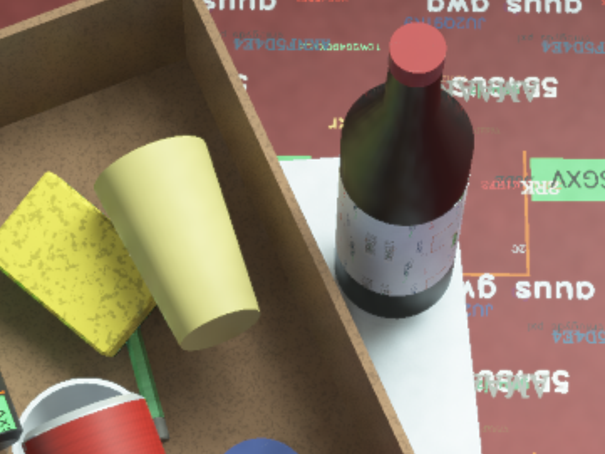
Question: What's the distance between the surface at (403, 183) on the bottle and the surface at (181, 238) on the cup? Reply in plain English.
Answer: Straight-line distance, the surface at (403, 183) on the bottle to the surface at (181, 238) on the cup: 0.5 ft.

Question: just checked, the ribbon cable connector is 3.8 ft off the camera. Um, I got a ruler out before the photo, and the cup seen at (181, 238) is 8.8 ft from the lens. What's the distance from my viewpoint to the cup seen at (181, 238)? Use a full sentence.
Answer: The cup seen at (181, 238) sits 8.8 ft from the camera.

